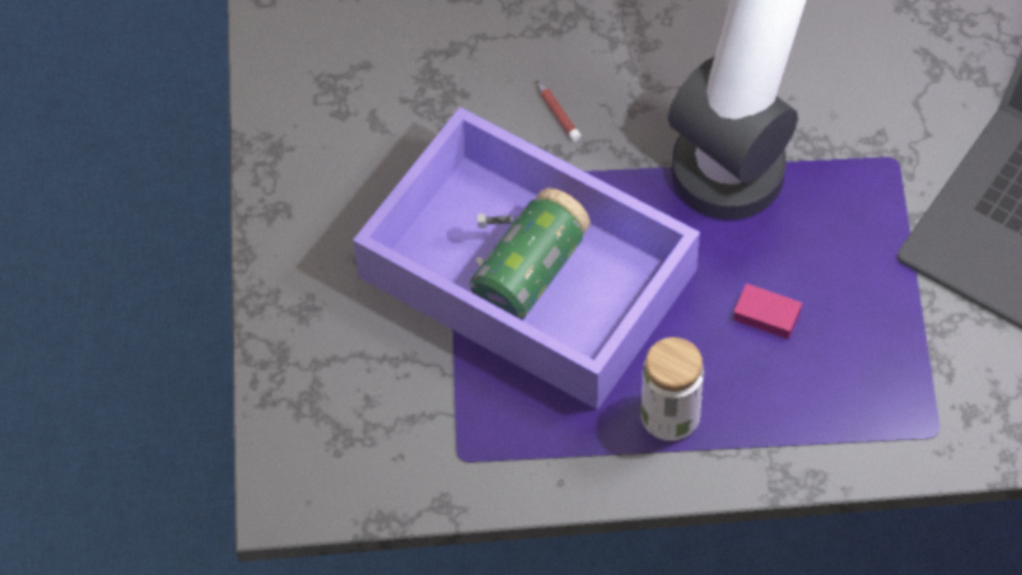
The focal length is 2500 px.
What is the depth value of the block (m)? 2.63
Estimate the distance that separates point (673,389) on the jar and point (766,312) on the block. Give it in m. 0.2
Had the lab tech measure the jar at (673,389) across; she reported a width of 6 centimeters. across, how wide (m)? 0.06
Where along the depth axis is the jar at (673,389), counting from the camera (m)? 2.53
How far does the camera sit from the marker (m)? 2.83
